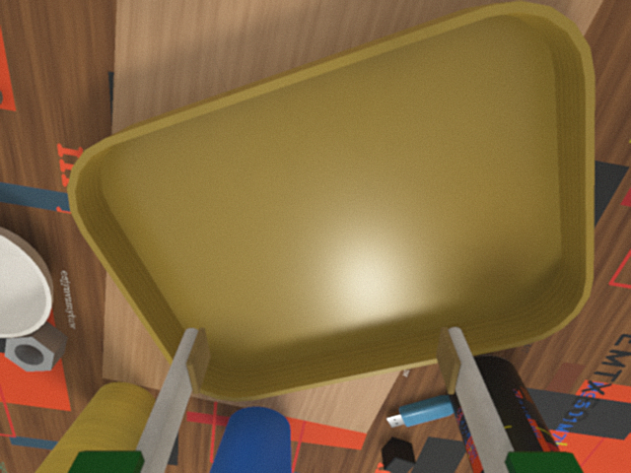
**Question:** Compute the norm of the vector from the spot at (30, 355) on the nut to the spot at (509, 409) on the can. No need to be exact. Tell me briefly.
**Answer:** Estimated: 33 centimeters.

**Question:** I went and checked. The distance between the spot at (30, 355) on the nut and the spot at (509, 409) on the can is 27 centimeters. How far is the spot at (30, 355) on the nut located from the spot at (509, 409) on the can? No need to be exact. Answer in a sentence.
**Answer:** I get 27 centimeters.

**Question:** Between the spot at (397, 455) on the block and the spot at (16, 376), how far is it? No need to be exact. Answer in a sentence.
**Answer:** I get 25 centimeters.

